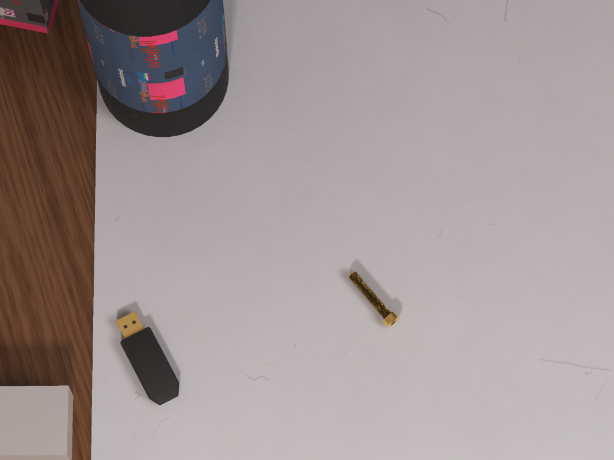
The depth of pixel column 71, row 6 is 121.3 centimeters.
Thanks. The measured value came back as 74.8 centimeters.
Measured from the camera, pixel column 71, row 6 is 74.8 centimeters away.
